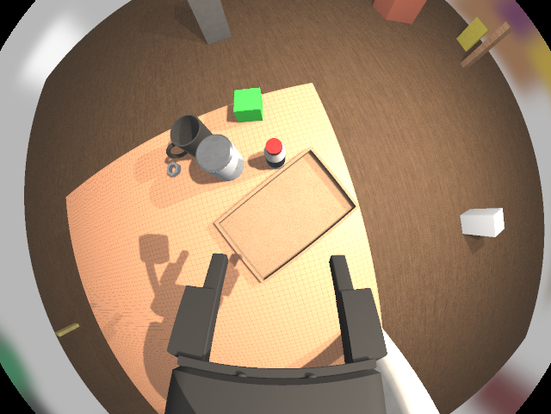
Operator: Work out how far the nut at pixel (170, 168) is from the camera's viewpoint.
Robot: 0.442 m
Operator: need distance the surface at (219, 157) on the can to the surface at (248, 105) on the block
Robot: 0.147 m
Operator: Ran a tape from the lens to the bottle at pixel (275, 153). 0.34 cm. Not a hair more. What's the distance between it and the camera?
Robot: That 0.34 cm doesn't fit this picture. I'd estimate 0.34 m.
